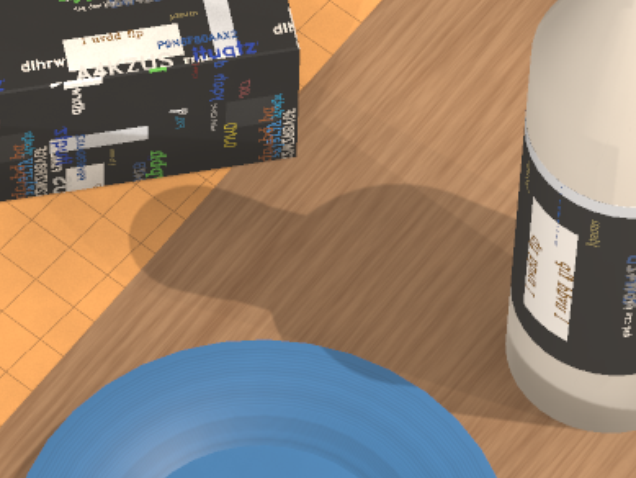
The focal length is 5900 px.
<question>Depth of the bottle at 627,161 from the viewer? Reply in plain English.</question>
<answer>It's roughly 2.06 m from the lens.</answer>
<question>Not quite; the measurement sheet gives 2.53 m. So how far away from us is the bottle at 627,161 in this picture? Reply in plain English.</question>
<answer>The stated value is 2.53 m.</answer>
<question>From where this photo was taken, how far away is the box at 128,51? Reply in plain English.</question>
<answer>The camera is 2.72 m from the box at 128,51.</answer>
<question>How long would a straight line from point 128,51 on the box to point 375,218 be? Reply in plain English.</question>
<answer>Straight line: 0.15 m.</answer>
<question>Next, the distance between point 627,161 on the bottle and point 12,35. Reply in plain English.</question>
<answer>0.34 m</answer>
